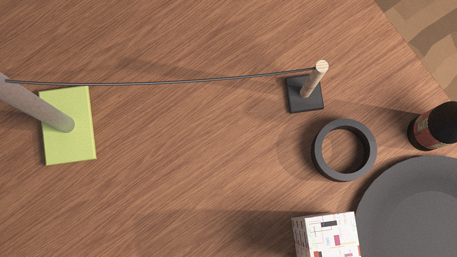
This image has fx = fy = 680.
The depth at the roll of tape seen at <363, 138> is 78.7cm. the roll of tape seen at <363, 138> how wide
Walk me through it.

Distance from the camera = 78.7 cm (as stated)
Endpoints: (321, 174), (367, 127)
Apparent size = sqrt((367 - 321)^2 + (174 - 127)^2) = 66 px
Actual size = distance from the camera * apparent size / focal length = 78.7 * 66 / 680 = 7.6 cm
